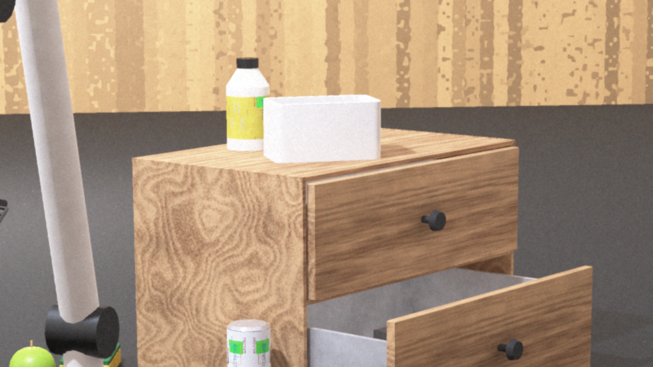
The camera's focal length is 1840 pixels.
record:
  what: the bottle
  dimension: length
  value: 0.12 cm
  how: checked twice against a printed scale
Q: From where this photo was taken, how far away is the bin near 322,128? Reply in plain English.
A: 2.36 meters.
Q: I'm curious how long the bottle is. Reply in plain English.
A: It looks closer to 0.12 meters, so I'd double-check that 0.12 cm.
